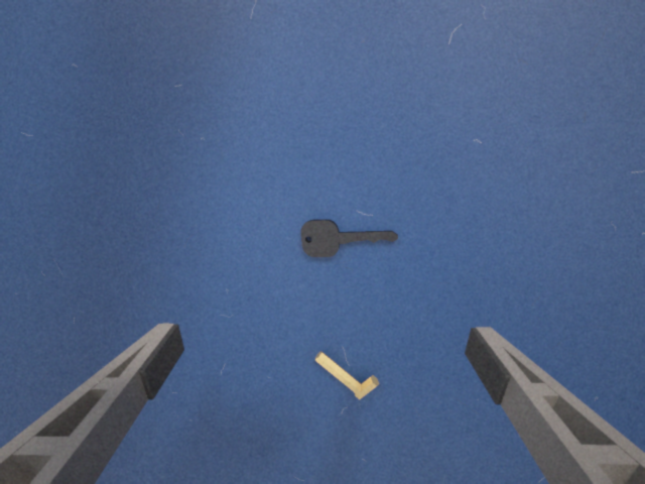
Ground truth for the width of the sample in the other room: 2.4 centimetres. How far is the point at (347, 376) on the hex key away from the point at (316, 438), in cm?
6.9 centimetres.
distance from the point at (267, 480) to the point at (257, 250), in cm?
20.7 centimetres.
